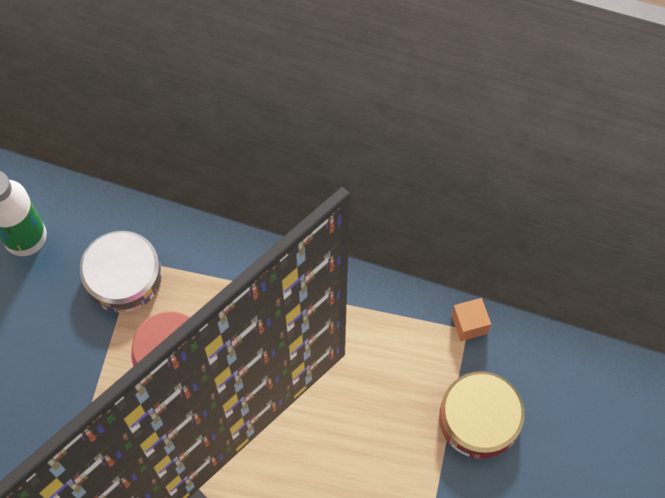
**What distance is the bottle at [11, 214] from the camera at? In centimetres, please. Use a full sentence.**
The bottle at [11, 214] is at a depth of 124 cm.

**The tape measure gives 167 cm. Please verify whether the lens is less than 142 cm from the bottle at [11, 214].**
No.

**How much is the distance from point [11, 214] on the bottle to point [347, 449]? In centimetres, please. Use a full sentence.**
The vector from point [11, 214] on the bottle to point [347, 449] has a length of 57 cm.

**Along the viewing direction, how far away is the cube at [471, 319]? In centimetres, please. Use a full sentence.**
The range from the camera to the cube at [471, 319] is 170 cm.

